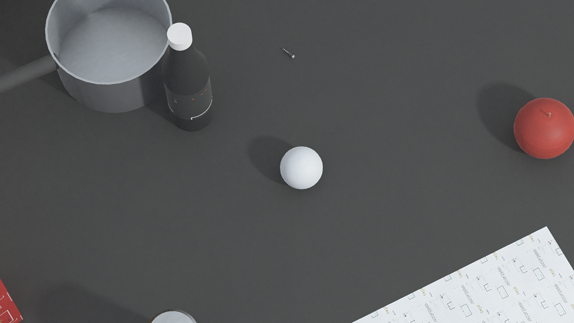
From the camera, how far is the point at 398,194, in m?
2.06 m
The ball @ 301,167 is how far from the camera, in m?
2.01 m
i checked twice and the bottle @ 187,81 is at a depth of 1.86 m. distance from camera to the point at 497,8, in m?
2.05 m
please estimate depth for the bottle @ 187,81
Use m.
1.86 m
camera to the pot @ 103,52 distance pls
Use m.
2.03 m
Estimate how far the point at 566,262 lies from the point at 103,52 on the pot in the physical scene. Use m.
0.66 m
